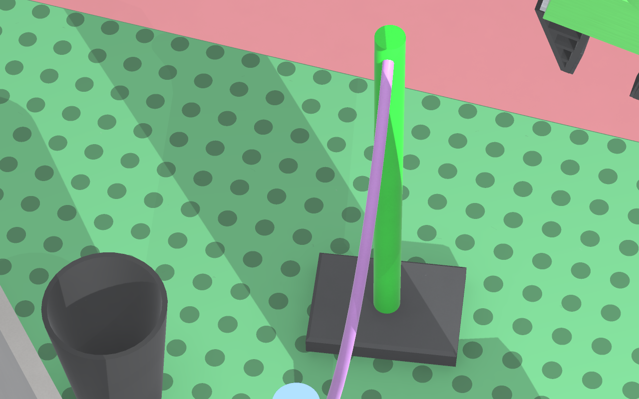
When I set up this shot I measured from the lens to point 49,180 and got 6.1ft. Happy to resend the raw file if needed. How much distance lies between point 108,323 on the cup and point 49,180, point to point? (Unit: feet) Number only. 0.6
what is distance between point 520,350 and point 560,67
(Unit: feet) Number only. 0.8
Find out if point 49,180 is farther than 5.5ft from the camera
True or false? True
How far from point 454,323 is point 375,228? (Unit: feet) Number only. 0.4
